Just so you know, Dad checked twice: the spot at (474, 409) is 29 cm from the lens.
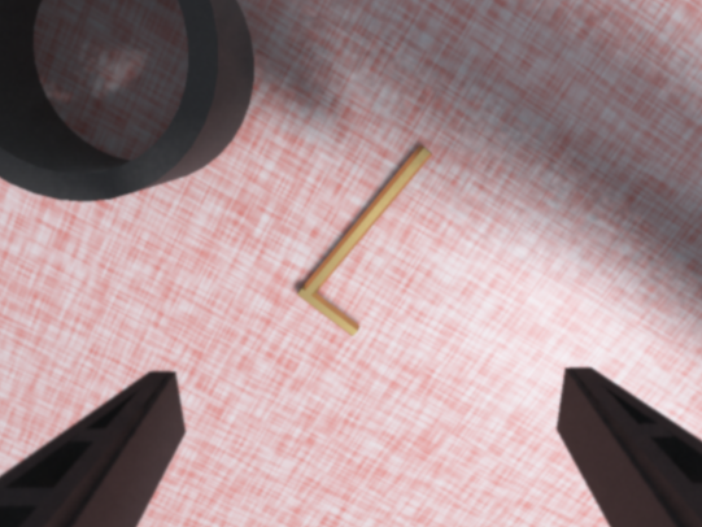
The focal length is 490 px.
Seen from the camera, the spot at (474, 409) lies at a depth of 29 cm.
